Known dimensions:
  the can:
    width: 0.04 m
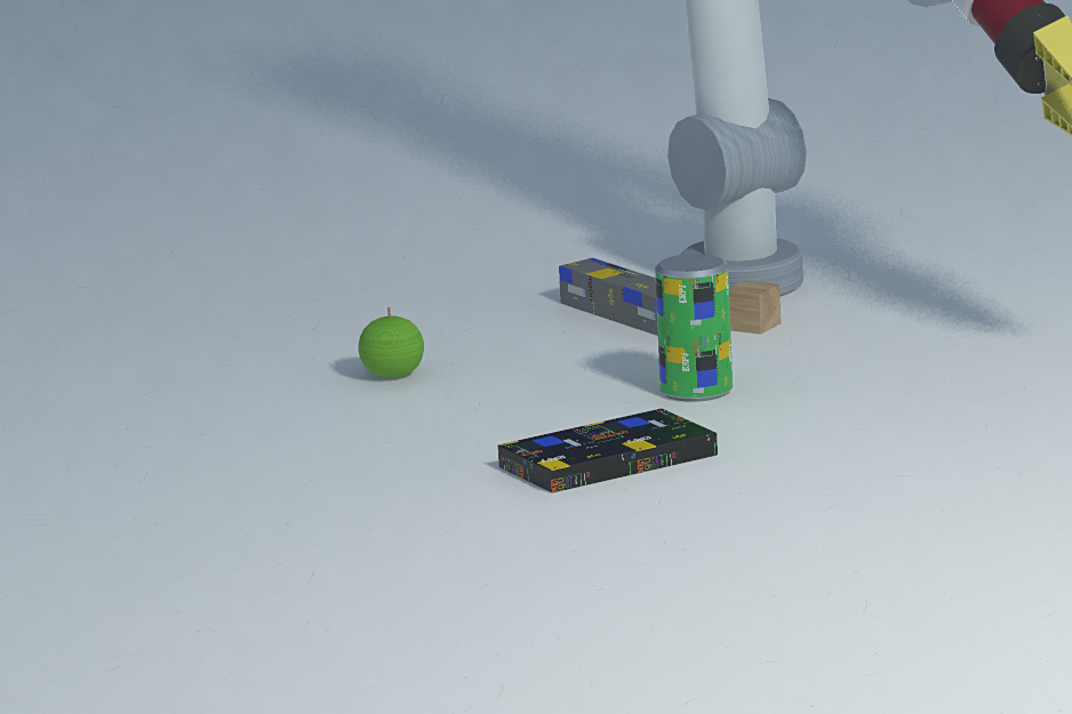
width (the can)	0.04 m
